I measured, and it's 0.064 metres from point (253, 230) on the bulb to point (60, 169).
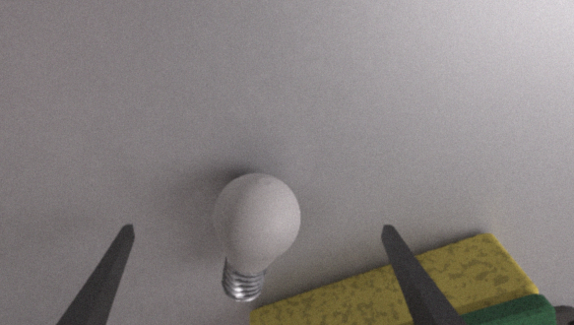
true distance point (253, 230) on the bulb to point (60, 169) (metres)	0.064
